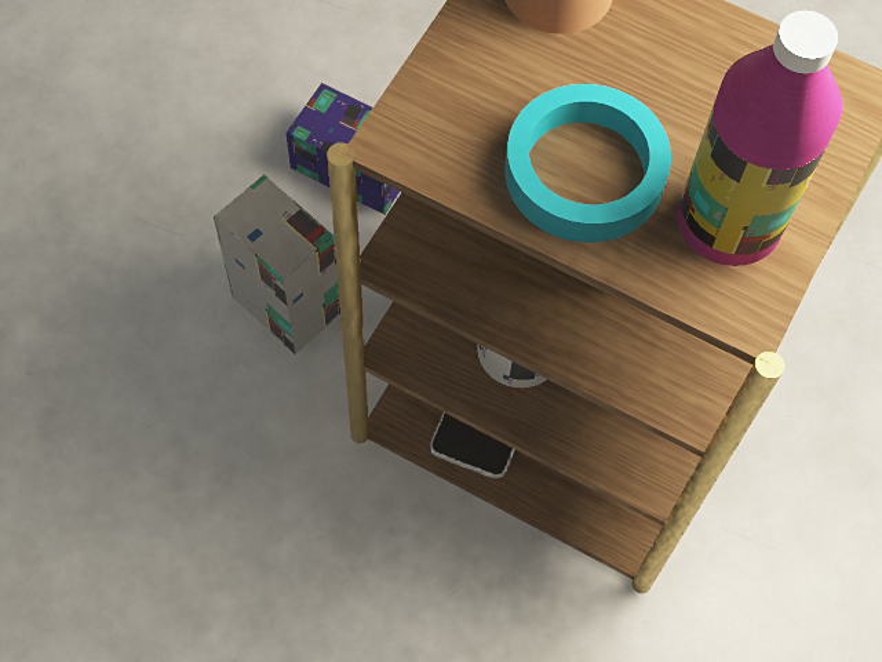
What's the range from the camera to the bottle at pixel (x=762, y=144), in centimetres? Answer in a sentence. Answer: The depth of the bottle at pixel (x=762, y=144) is 76.3cm.
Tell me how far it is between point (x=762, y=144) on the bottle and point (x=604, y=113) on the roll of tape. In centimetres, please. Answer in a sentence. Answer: The 3D distance between point (x=762, y=144) on the bottle and point (x=604, y=113) on the roll of tape comes to 16.8cm.
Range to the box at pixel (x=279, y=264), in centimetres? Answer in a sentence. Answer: The z-distance from the camera to the box at pixel (x=279, y=264) is 125.4cm.
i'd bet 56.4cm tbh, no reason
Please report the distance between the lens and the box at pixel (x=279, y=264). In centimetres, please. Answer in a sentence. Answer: The depth of the box at pixel (x=279, y=264) is 125.4cm.
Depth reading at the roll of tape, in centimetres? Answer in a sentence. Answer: The range from the camera to the roll of tape is 91.1cm.
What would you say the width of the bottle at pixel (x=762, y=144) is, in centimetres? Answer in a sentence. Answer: For the bottle at pixel (x=762, y=144), the width is 6.5cm.
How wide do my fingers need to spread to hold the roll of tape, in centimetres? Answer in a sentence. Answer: Width-wise, the roll of tape comes in at 10.1cm.
